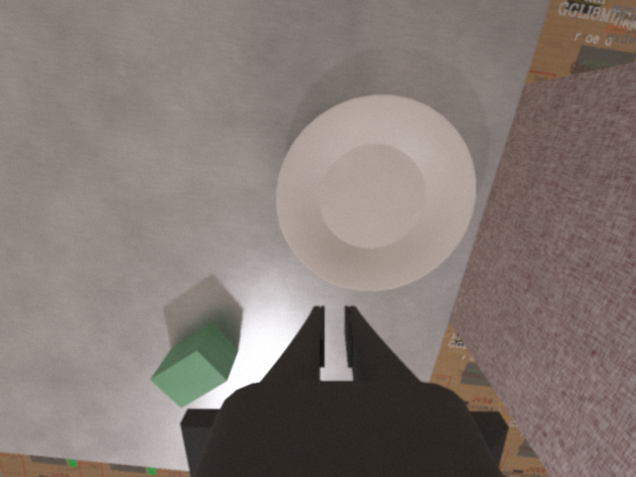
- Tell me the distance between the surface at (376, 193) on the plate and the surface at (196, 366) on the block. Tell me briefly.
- 9.1 inches or so.
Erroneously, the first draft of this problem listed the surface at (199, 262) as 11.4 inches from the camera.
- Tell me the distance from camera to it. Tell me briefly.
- Close to 12.2 inches.
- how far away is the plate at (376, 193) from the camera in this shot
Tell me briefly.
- Close to 11 inches.
